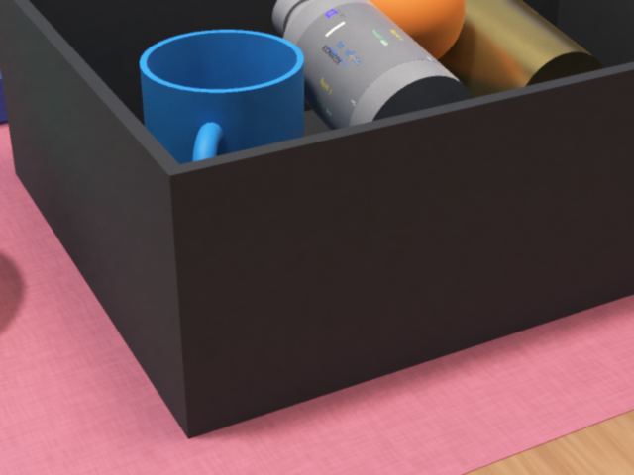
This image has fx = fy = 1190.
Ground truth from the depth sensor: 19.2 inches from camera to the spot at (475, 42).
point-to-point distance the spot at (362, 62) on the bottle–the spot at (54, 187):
4.9 inches
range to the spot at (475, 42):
19.2 inches
